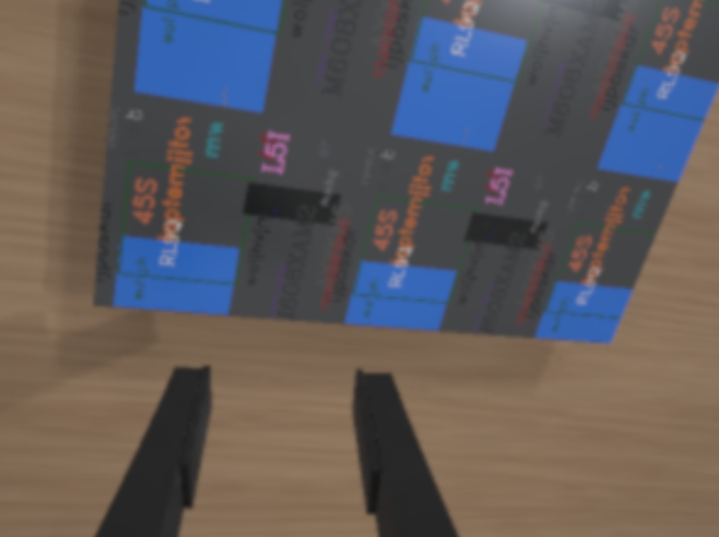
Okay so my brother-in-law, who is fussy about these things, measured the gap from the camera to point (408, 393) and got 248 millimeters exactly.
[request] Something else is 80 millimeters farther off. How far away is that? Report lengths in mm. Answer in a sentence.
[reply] Going by the figure you gave, it's 328 millimeters.
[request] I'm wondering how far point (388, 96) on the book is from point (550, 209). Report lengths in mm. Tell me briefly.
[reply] 74 millimeters
